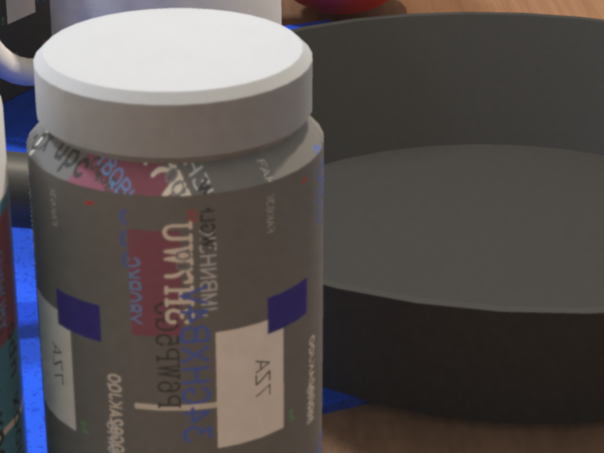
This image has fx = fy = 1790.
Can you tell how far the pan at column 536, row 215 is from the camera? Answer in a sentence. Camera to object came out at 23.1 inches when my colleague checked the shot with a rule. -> That's 23.1 inches.
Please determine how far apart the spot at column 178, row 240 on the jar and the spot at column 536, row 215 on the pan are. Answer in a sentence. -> It comes to 9.9 inches.
